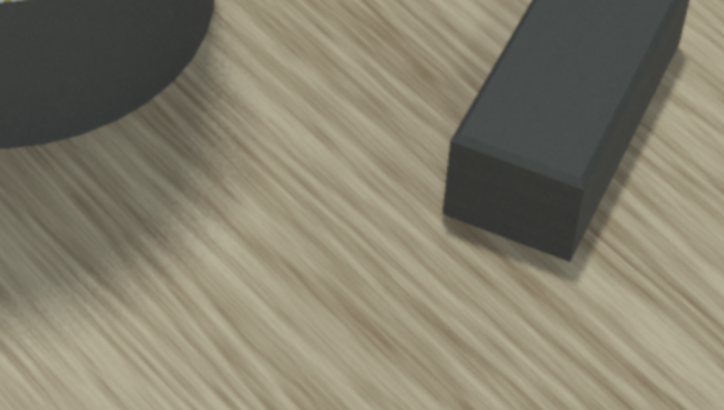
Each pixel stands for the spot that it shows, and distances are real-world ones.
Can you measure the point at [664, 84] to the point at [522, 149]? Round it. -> approximately 2 inches
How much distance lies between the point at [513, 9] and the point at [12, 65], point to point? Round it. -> approximately 4 inches
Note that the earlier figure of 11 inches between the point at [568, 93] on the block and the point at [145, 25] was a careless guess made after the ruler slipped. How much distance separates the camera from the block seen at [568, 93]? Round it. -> approximately 15 inches
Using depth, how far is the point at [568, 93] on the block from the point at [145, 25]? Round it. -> approximately 3 inches
